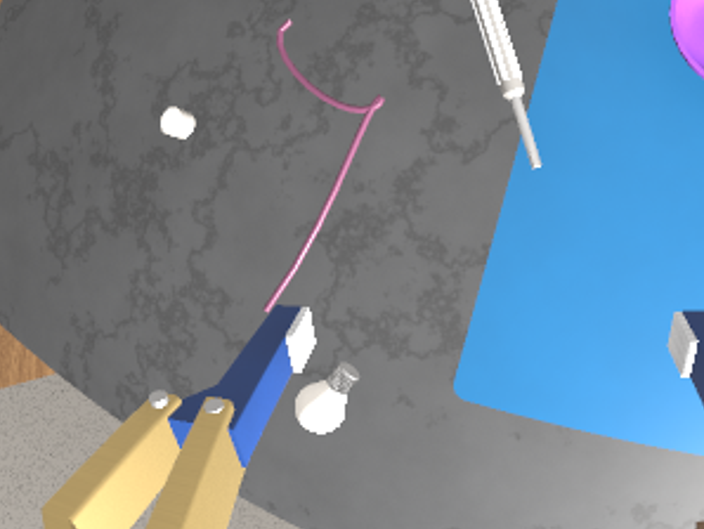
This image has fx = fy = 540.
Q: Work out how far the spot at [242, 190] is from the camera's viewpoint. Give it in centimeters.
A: 33.7 cm
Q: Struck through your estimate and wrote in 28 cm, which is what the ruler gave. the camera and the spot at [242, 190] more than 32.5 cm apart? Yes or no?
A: No
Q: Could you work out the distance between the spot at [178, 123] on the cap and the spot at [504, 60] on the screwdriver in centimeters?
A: 17.1 cm
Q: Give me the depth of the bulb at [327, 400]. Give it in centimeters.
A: 24.9 cm
